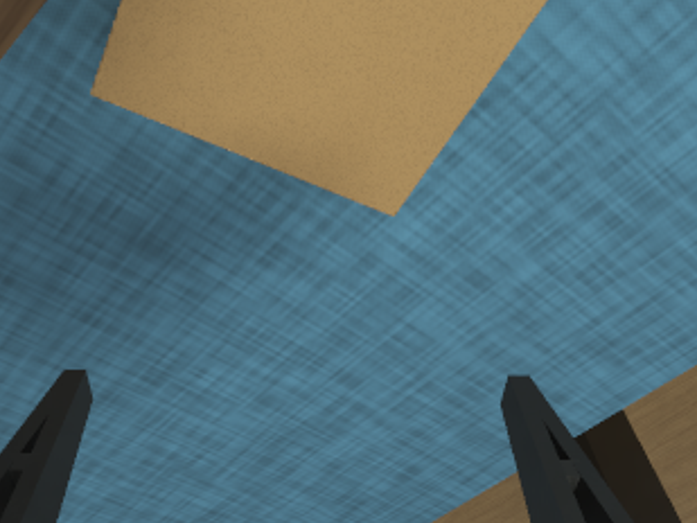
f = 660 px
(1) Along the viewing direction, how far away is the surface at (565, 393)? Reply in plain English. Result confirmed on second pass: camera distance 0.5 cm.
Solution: It looks closer to 0.503 meters, so I'd double-check that 0.5 cm.
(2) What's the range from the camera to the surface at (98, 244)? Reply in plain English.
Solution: I'd estimate 0.375 meters.
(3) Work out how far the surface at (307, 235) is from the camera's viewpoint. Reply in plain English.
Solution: I'd estimate 0.386 meters.
